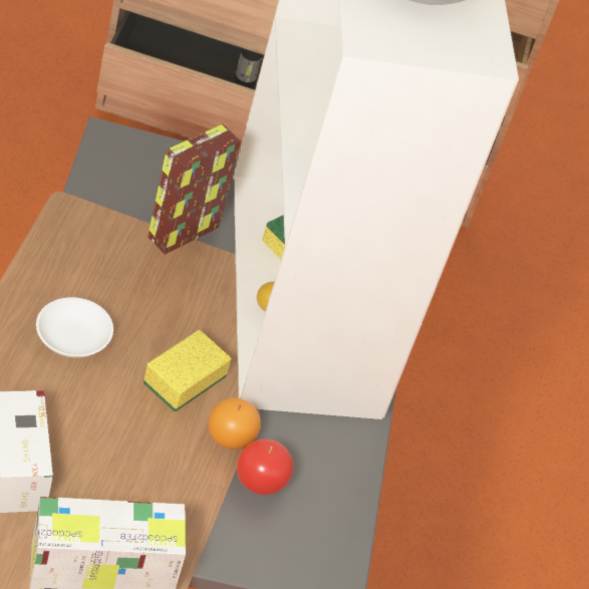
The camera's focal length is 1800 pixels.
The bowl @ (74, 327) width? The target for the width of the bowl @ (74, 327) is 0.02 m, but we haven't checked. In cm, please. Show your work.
Depth ≈ 230.8 cm
Opposite edges: (36, 328), (112, 328)
Span in pixels = 112 − 36 = 76 px
True span = depth × span in pixels ÷ focal length = 230.8 × 76 ÷ 1800 = 9.7 cm
